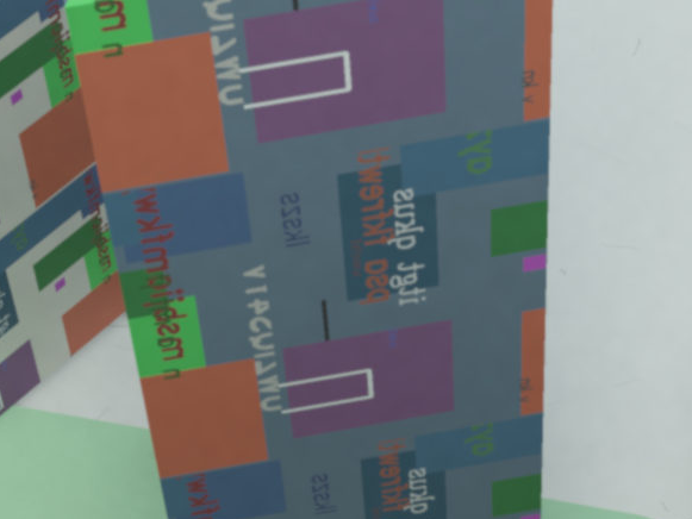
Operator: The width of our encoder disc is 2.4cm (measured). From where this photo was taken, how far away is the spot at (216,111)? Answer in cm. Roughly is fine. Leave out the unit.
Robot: 33
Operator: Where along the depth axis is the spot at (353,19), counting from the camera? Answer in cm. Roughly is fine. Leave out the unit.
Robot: 32
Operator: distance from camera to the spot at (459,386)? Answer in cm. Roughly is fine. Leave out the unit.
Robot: 39
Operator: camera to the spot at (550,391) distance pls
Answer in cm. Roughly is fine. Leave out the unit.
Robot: 50
